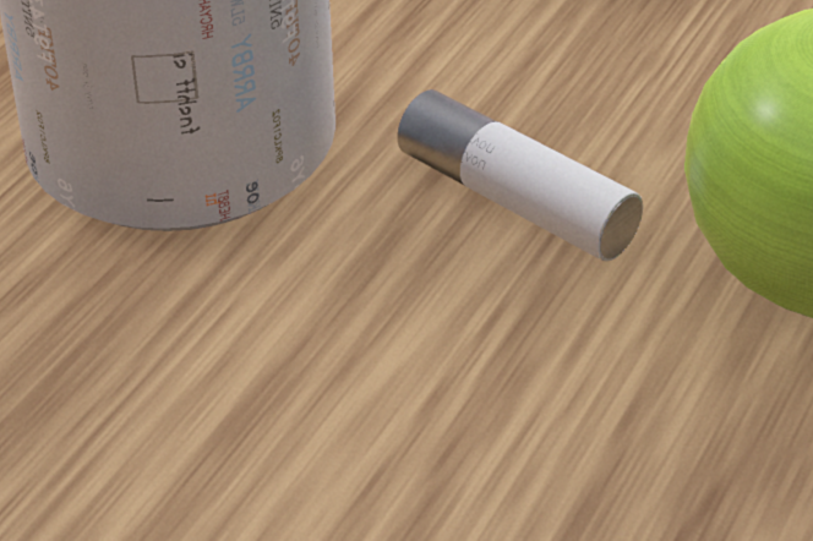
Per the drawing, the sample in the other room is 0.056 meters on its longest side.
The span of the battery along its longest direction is 0.07 meters.
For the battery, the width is 0.02 meters.
